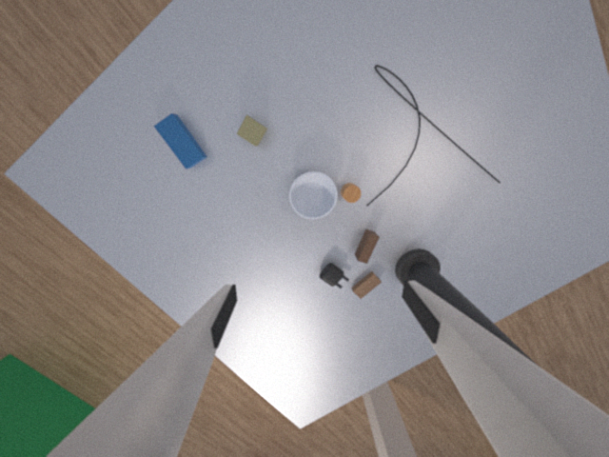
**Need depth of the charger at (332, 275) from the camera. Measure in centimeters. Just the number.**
49.1

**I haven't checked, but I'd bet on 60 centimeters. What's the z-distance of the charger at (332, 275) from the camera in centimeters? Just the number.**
49.1

